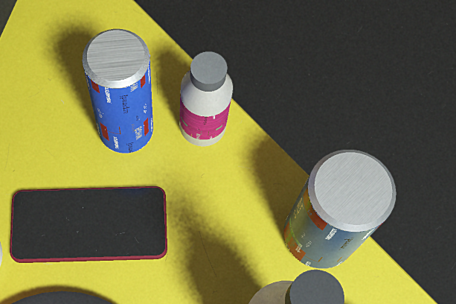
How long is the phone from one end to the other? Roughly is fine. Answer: About 14 centimeters.
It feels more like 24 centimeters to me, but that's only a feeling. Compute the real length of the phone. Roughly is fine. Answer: About 14 centimeters.
